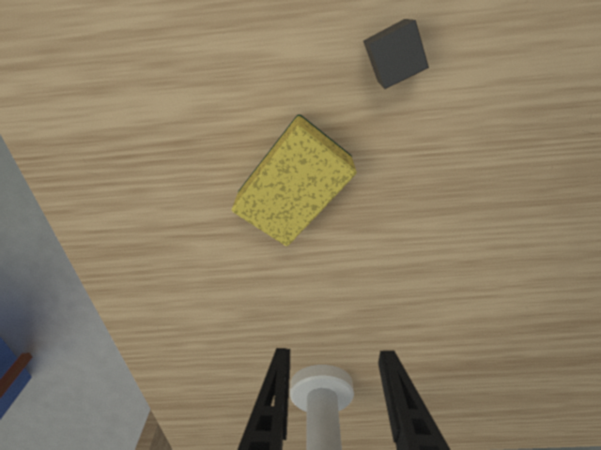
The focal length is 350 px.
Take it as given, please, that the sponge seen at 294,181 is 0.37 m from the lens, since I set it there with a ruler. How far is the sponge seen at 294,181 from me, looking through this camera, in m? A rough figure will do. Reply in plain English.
The answer is 0.37 m.
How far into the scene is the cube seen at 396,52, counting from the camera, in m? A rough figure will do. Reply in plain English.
The depth is 0.31 m.
